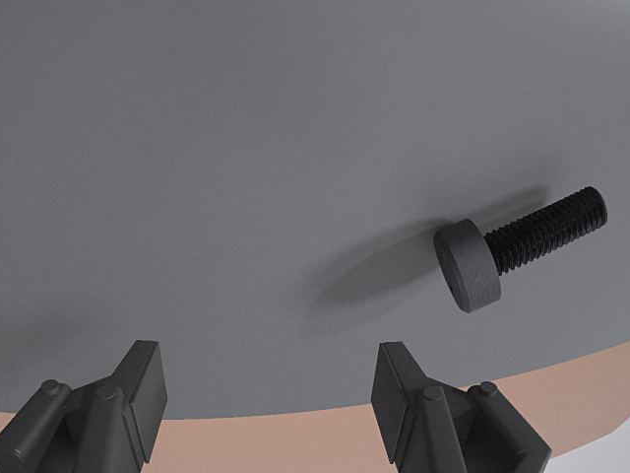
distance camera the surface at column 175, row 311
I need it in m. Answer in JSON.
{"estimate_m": 0.189}

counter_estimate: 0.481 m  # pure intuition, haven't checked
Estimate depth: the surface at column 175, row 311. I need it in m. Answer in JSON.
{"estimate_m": 0.189}

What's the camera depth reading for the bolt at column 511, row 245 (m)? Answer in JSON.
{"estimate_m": 0.163}

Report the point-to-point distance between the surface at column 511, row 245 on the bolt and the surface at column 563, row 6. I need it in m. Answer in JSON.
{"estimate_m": 0.099}

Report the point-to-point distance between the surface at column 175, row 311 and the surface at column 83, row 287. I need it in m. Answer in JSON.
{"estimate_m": 0.046}

